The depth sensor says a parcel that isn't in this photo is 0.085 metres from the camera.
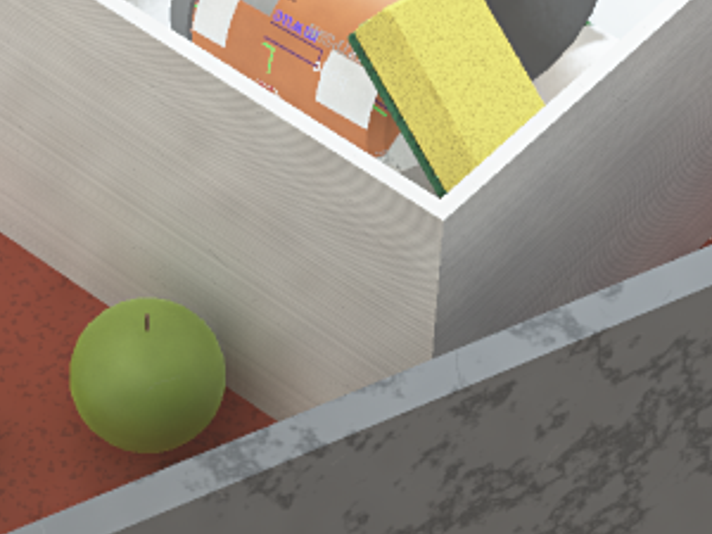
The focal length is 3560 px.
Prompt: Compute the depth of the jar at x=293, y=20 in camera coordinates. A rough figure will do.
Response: Around 1.7 metres.

